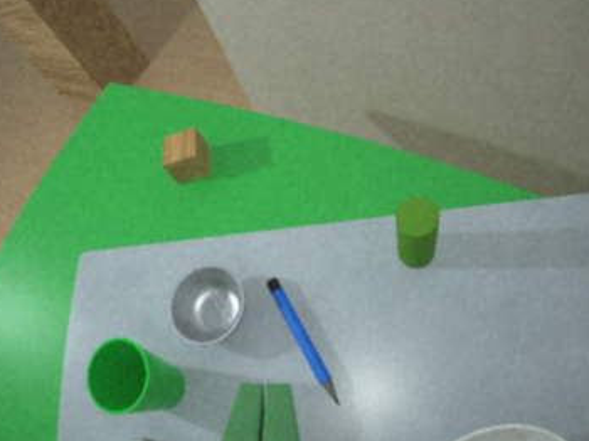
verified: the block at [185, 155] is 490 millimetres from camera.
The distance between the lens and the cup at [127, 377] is 396 millimetres.
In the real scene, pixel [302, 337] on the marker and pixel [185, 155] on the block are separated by 247 millimetres, point to point.
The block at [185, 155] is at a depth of 490 millimetres.
